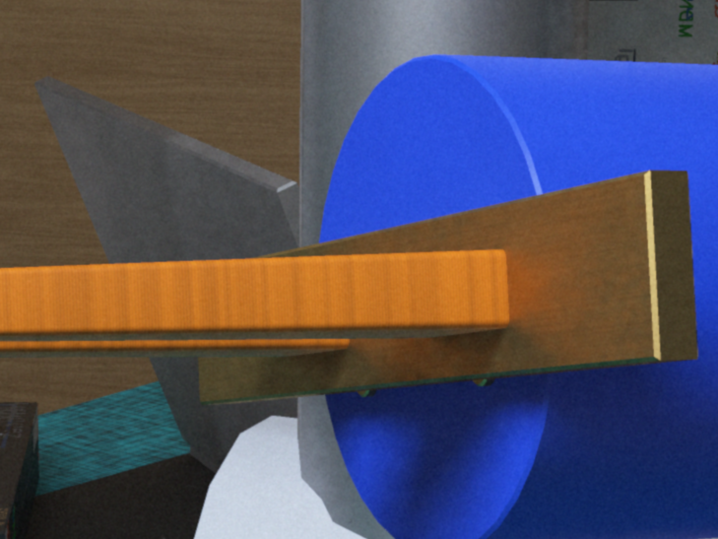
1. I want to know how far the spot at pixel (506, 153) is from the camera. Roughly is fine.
12 in
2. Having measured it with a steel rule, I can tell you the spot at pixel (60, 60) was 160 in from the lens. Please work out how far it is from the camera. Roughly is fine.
160 in
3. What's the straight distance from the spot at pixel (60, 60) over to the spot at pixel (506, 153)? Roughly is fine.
150 in
